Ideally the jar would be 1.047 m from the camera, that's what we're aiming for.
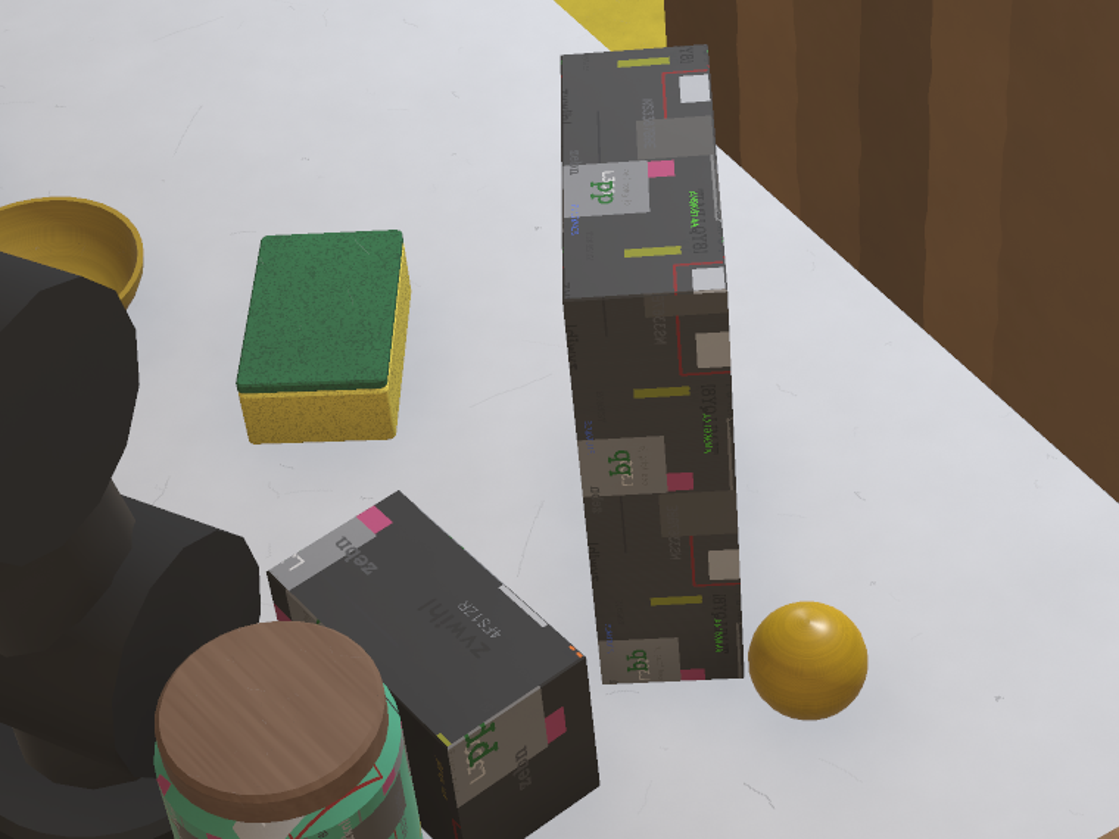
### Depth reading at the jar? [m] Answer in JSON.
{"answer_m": 0.866}

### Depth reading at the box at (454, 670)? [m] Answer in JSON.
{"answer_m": 0.948}

